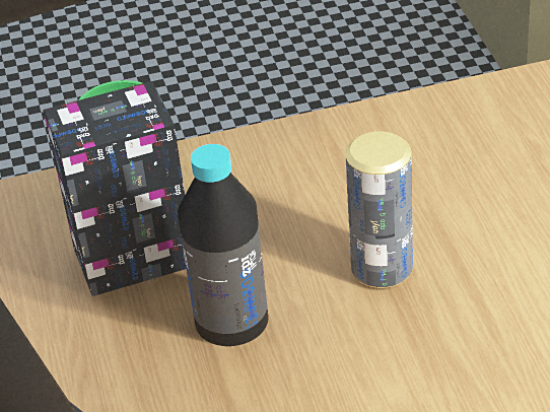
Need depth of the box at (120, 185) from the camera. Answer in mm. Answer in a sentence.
That's 1197 millimetres.
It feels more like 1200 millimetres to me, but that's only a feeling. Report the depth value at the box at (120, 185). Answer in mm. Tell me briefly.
Approximately 1197 millimetres.
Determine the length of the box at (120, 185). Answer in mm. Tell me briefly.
Approximately 168 millimetres.
